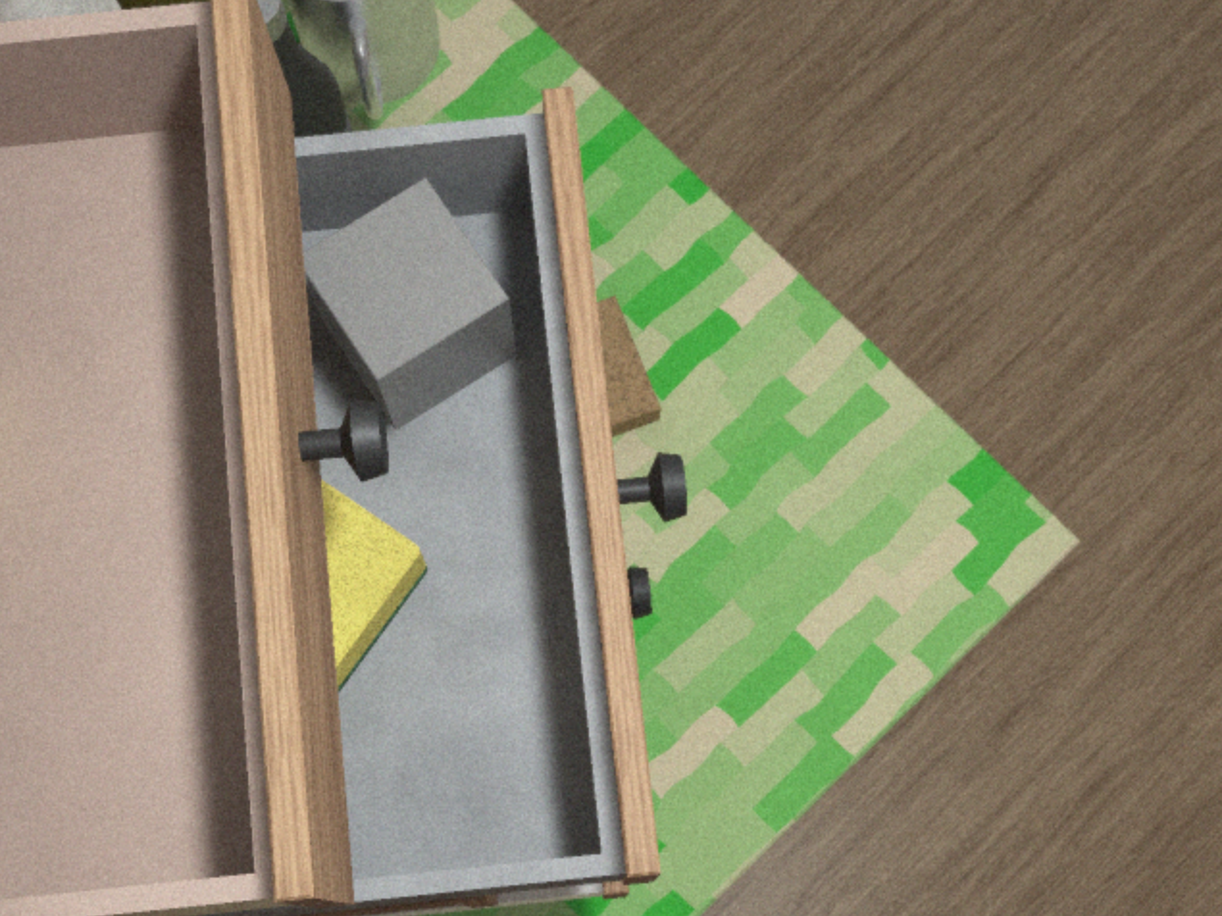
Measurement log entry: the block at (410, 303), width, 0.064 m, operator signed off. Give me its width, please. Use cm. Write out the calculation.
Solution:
Actual span = 6.4 cm (given)
So the width is 6.4 cm.
